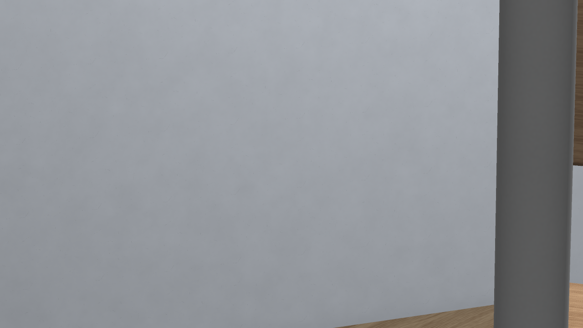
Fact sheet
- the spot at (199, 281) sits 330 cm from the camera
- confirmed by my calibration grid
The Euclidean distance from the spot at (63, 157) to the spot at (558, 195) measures 288 cm.
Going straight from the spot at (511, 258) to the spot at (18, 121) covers 284.3 cm.
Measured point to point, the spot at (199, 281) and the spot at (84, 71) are 49 cm apart.
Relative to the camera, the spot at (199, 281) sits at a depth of 330 cm.
